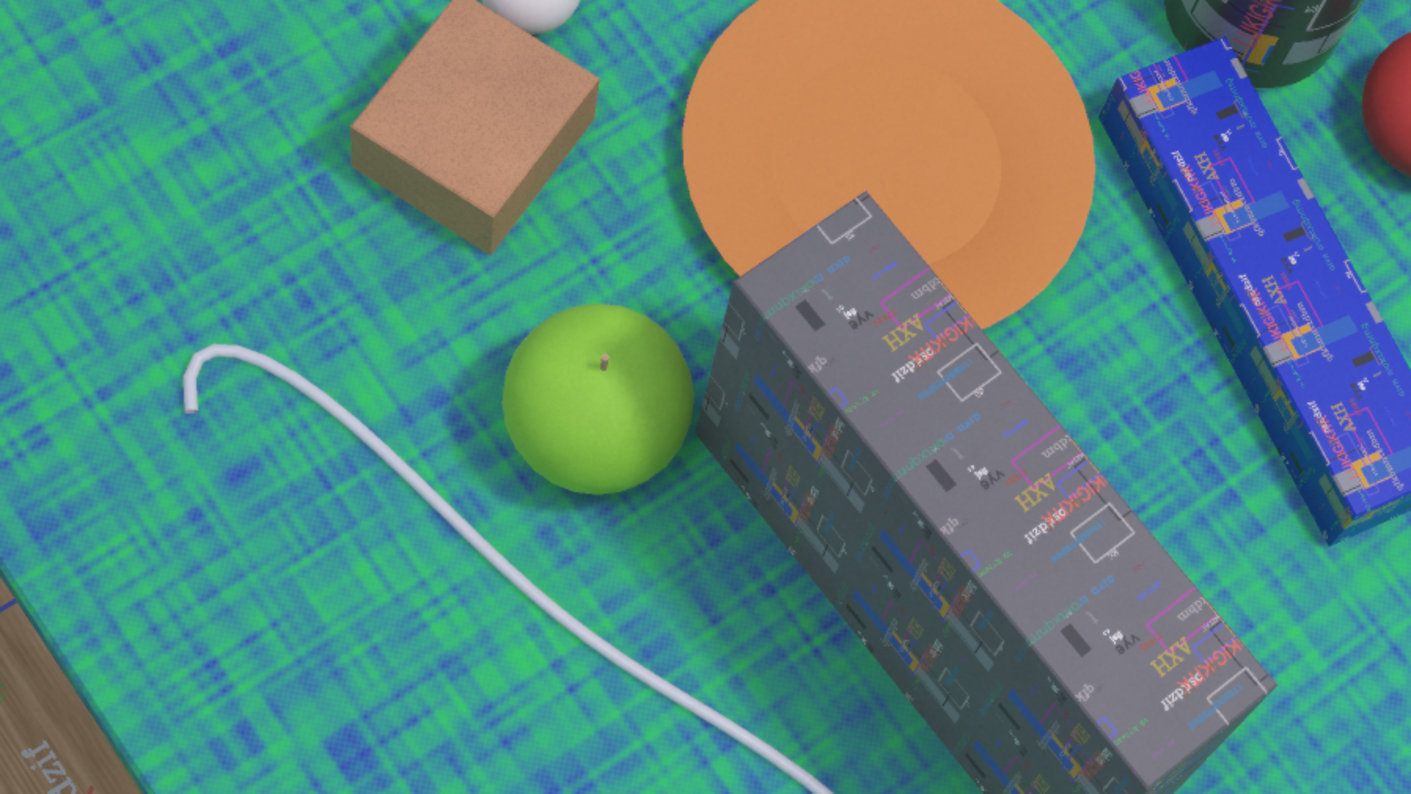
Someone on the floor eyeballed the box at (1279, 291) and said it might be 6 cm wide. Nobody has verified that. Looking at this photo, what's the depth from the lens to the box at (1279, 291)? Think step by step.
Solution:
Real size ≈ 5.7 cm
Edge pixels: (1210, 323), (1343, 252)
Size in the image = sqrt((1343 - 1210)^2 + (323 - 252)^2) = 151 px
Focal length ≈ 3150 px
Depth = focal length * real size / size in the image = 3150 * 5.7 / 151 = 118.9 cm
